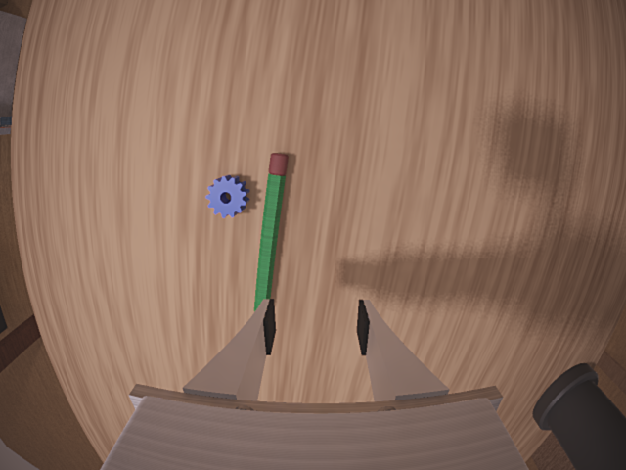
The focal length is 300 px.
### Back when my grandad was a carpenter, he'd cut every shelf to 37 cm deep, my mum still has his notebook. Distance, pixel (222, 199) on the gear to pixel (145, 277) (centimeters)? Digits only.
8.6

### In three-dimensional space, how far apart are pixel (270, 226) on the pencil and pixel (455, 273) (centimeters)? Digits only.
12.3

